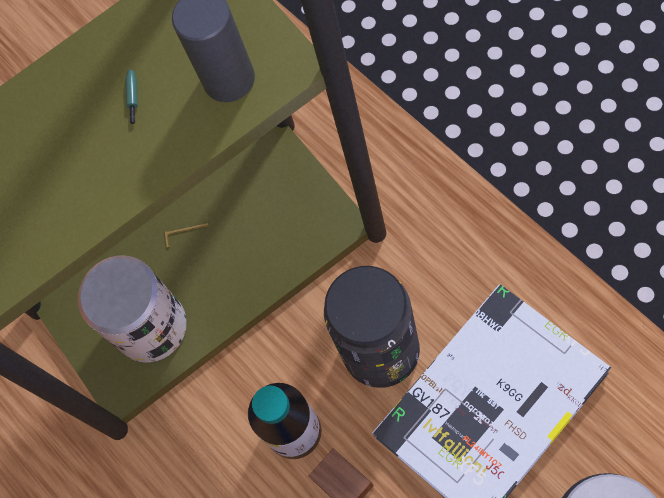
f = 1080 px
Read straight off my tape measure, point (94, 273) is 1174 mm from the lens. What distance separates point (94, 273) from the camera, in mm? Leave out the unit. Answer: 1174
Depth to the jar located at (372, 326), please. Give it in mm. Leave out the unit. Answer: 1082
